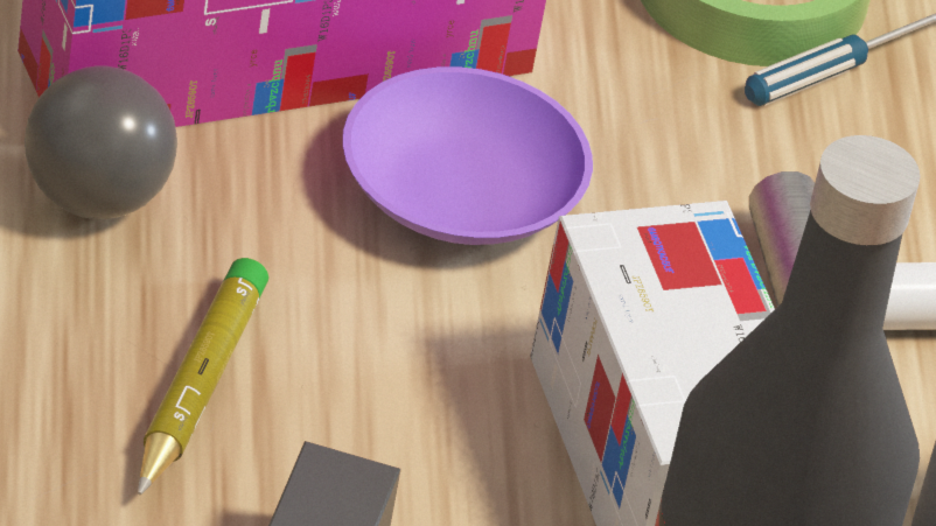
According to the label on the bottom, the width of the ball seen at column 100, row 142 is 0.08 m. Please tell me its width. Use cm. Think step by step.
Physical size: about 8.0 cm (from the question)
So the width is 8.0 cm.
